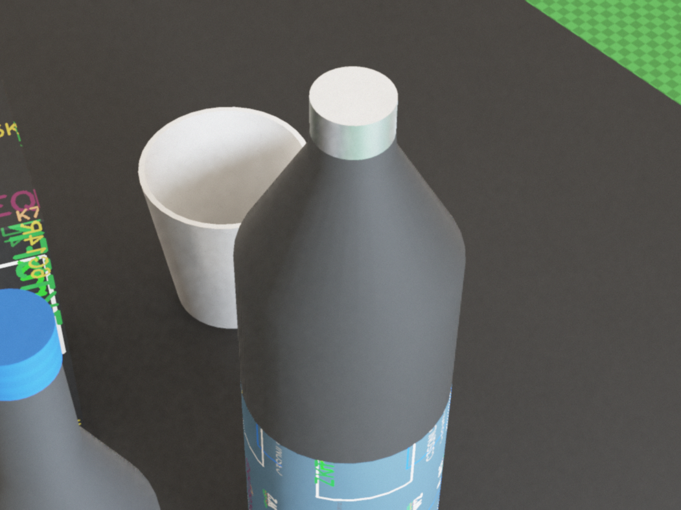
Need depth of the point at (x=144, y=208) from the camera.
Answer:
approx. 0.897 m
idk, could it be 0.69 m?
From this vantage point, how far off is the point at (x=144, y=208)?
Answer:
approx. 0.897 m
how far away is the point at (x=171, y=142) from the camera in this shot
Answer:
approx. 0.81 m
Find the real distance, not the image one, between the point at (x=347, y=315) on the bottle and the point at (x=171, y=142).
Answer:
approx. 0.307 m
